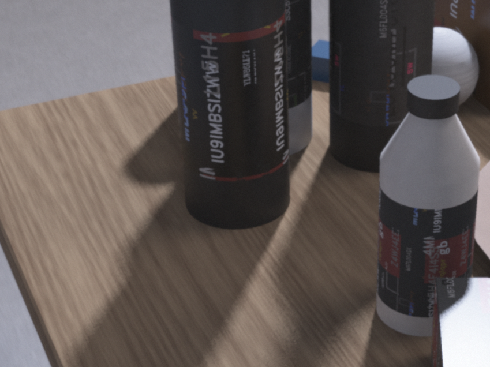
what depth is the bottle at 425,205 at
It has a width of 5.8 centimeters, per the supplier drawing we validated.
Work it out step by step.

True size ≈ 5.8 cm, as given
Edges: (378, 204), (476, 207)
Apparent size = √((476 - 378)² + (207 - 204)²) = 98 px
Focal length ≈ 1280 px
Distance from the camera = focal length × true size / apparent size = 1280 × 5.8 / 98 = 75.8 cm
